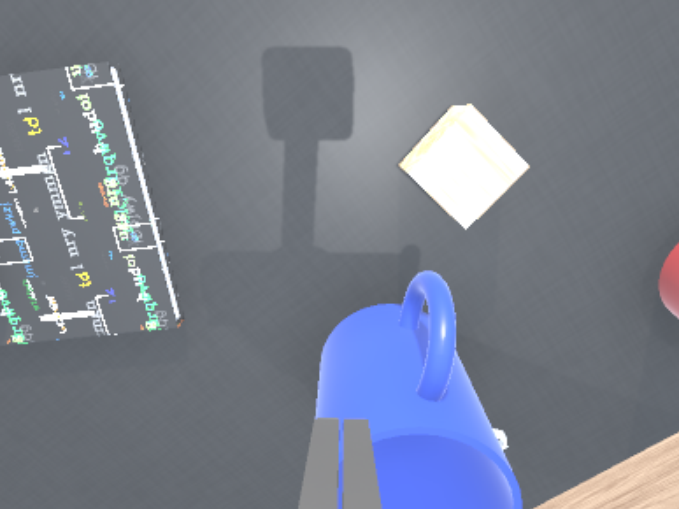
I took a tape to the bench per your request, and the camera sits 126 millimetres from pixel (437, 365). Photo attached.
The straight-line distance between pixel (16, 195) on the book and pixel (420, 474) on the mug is 185 millimetres.
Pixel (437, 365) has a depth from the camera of 126 millimetres.
